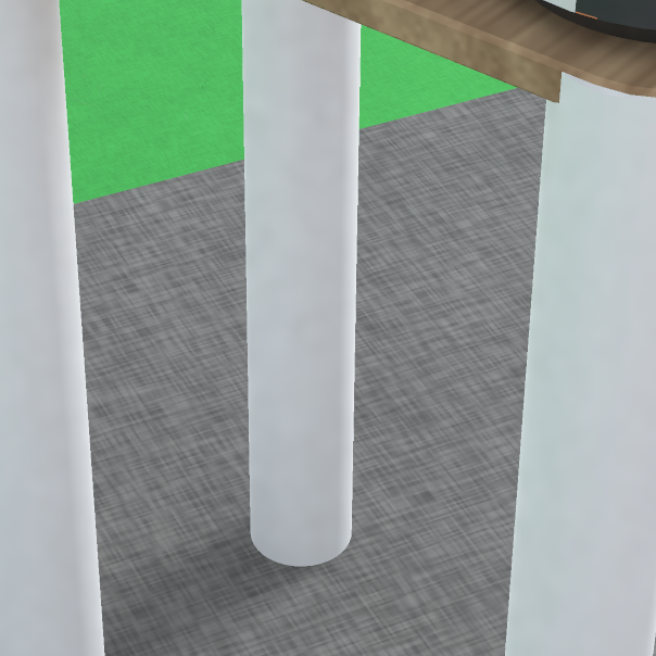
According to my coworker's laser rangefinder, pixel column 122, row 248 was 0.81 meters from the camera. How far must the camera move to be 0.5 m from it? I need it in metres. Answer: It works out to 0.31 m.
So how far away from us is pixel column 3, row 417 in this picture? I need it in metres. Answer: That's 0.55 m.
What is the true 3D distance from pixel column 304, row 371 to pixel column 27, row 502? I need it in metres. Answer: It comes to 0.107 m.
